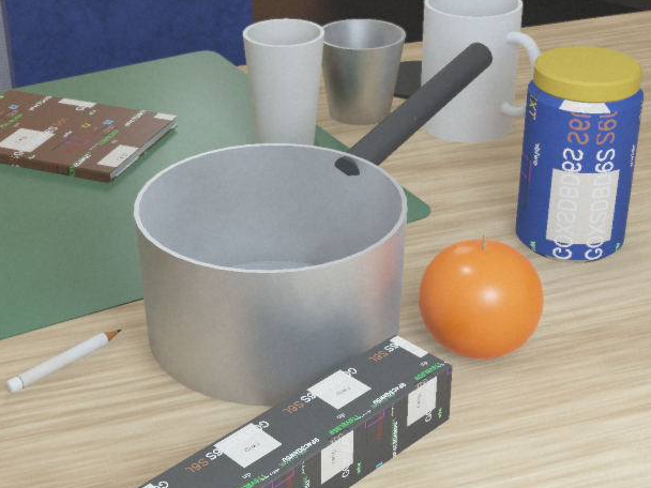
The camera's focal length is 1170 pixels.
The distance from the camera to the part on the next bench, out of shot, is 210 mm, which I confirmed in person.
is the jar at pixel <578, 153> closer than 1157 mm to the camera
Yes.
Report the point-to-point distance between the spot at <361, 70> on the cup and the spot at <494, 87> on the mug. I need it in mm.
My estimate is 115 mm.
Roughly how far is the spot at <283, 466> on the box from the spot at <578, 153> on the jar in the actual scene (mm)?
They're about 329 mm apart.
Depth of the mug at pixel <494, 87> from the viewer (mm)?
The mug at pixel <494, 87> sits about 1003 mm away.
